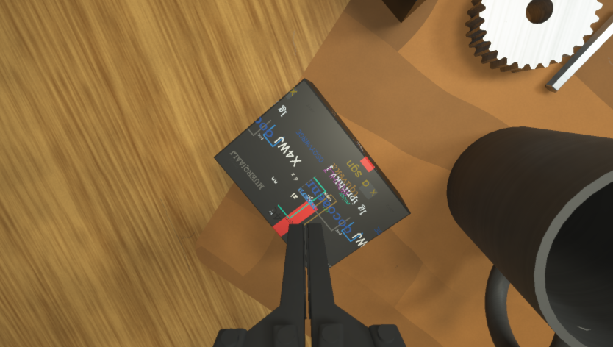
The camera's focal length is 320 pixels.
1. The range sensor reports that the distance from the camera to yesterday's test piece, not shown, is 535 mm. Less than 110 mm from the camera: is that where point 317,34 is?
no
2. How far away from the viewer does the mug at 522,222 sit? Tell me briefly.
Along the camera's viewing axis, the mug at 522,222 is 108 mm out.
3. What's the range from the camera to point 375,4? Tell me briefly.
The z-distance from the camera to point 375,4 is 168 mm.
